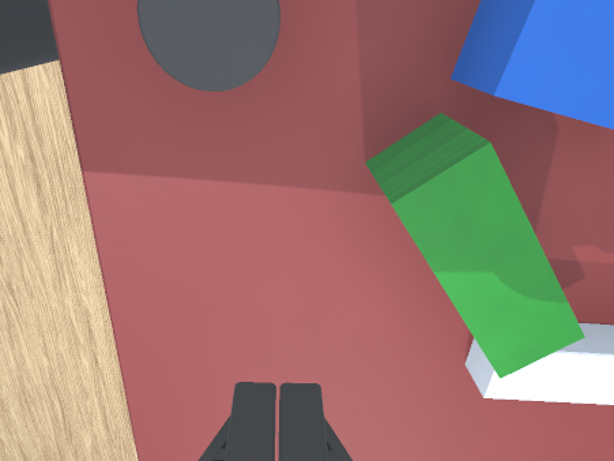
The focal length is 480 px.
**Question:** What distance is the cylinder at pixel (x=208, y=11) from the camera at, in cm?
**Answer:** 16.6

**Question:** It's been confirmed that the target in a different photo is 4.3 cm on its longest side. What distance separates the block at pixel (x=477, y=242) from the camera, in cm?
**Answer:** 19.2

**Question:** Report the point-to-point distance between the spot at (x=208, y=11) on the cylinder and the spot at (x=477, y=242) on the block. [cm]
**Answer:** 12.9

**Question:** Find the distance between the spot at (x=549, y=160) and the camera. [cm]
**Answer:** 23.9

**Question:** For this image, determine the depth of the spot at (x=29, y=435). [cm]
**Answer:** 116.2

